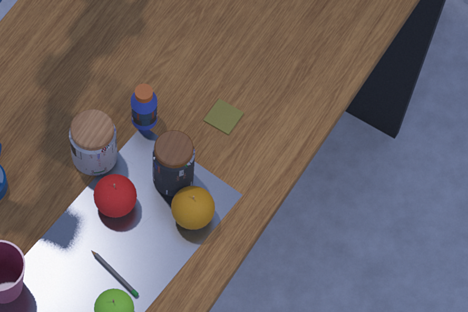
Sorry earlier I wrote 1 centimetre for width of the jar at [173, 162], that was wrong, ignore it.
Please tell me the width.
Roughly 7 centimetres.
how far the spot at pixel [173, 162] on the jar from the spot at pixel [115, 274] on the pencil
Roughly 21 centimetres.
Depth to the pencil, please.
Roughly 212 centimetres.
